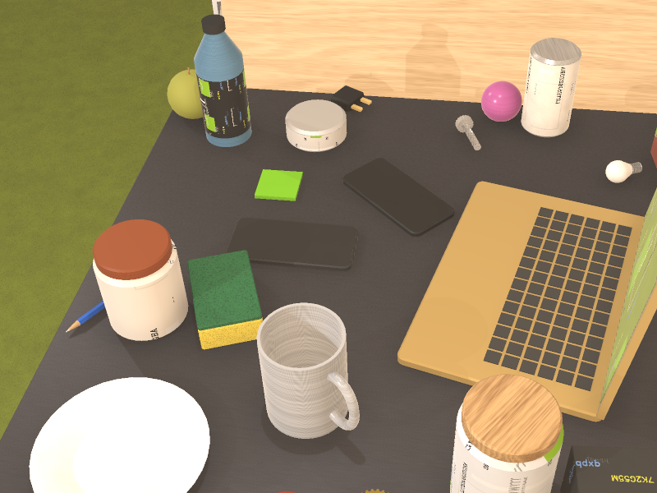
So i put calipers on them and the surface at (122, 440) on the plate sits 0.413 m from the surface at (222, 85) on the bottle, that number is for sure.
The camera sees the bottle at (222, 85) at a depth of 0.961 m.
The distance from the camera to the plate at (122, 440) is 0.724 m.
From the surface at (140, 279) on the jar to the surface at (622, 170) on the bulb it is 0.51 m.
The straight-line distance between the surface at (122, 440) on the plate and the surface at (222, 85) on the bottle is 0.413 m.
